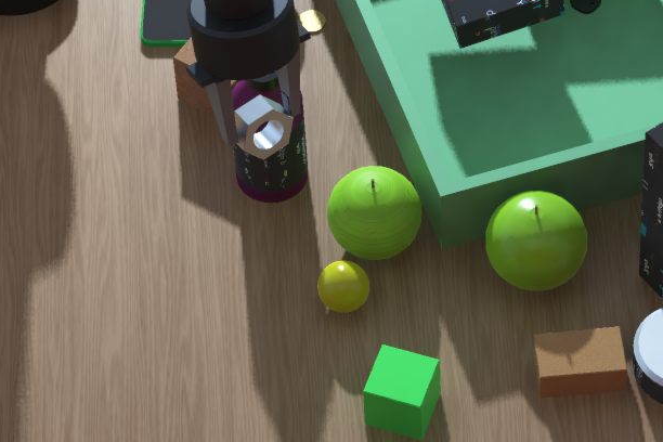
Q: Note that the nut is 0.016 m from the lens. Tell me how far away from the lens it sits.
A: 0.016 m can't be right. It looks like about 2.67 m.
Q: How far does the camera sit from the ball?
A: Somewhere near 2.98 m.
